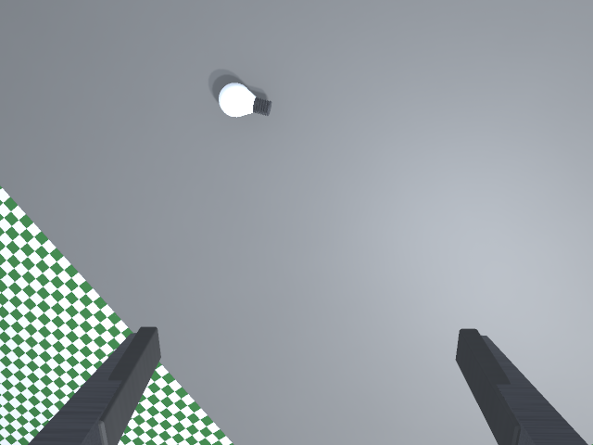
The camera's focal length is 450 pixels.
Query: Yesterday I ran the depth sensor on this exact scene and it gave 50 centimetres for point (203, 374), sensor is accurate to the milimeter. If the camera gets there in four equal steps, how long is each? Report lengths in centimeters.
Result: Going by the figure you gave, it's 12.5 centimetres.
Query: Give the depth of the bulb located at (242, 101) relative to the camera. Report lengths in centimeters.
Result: It's 38.6 centimetres away.
